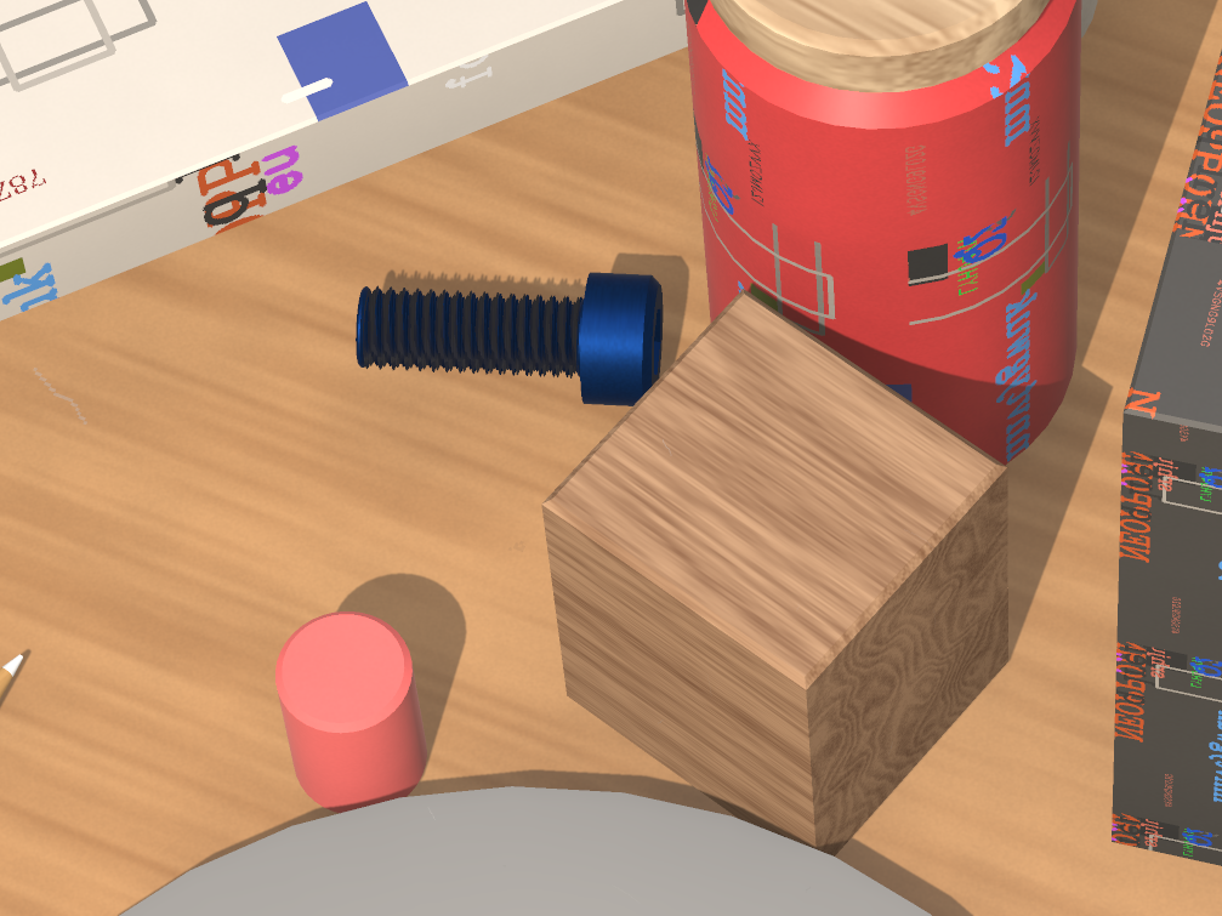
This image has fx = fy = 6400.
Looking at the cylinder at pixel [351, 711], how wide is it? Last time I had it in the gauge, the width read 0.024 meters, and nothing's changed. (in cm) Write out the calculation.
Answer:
True size = 2.4 cm (as stated)
No estimate is needed, so the answer is 2.4 cm.
